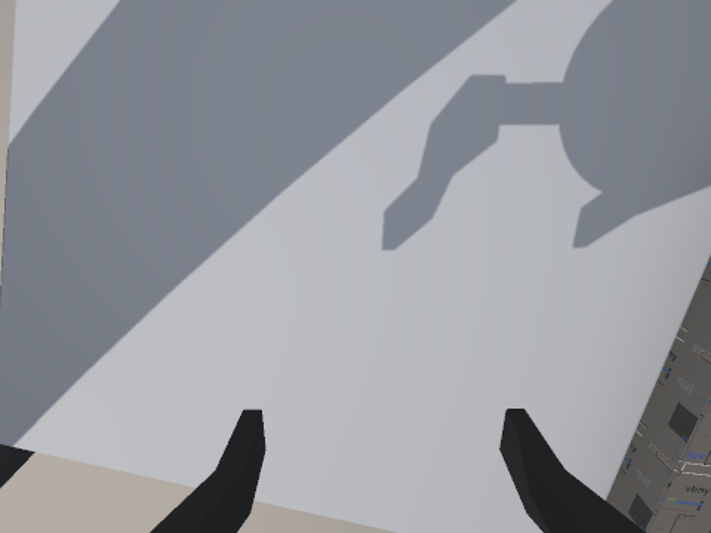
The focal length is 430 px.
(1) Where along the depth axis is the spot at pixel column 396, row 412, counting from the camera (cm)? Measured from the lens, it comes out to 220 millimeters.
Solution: 22 cm
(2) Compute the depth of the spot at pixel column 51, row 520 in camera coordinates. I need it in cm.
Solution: roughly 108 cm
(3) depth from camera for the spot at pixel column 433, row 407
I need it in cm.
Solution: roughly 22 cm
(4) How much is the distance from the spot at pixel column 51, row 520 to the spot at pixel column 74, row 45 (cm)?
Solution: roughly 135.5 cm
